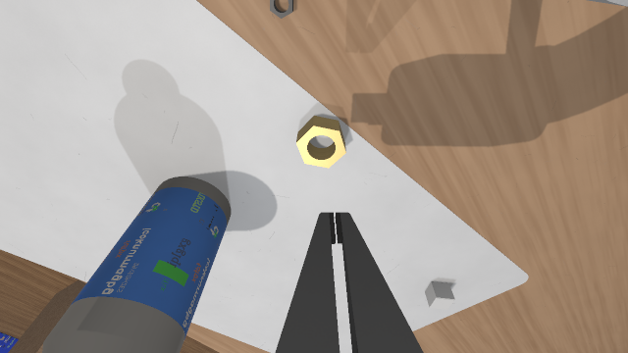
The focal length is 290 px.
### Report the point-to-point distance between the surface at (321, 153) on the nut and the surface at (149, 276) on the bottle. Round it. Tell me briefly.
Around 0.14 m, point to point.

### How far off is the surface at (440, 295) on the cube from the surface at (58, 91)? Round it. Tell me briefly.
I get 0.39 m.

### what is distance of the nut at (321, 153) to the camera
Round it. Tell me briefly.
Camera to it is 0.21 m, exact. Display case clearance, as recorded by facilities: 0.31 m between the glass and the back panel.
I'll go with the given 0.21 m.

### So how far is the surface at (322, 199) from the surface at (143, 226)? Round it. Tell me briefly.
It comes to 0.13 m.

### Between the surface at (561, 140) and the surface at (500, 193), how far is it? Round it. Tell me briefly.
0.05 m

